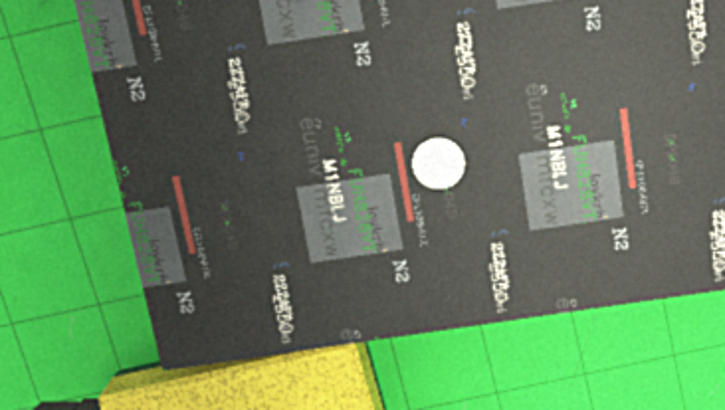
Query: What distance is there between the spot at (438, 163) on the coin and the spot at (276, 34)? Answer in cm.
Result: 7.3cm
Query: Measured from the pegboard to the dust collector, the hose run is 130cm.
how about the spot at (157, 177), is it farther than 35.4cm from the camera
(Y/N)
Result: Y
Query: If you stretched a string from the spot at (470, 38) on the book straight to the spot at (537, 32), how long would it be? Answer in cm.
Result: 2.4cm
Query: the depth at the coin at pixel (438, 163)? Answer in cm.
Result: 40.5cm
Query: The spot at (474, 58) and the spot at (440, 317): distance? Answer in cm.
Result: 9.8cm
